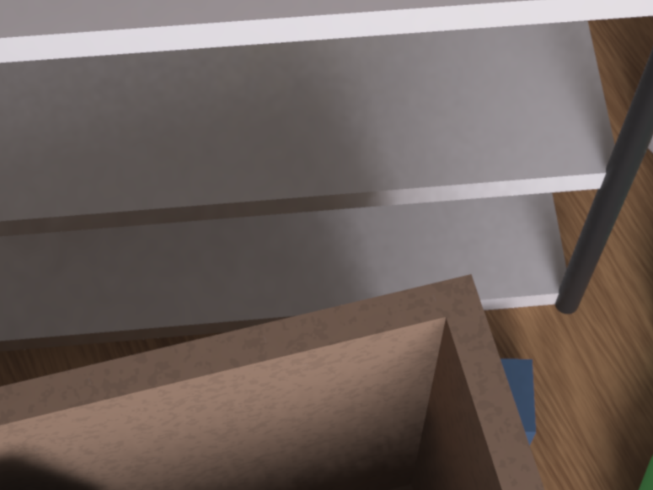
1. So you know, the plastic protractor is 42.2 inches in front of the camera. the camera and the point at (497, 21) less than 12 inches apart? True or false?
false
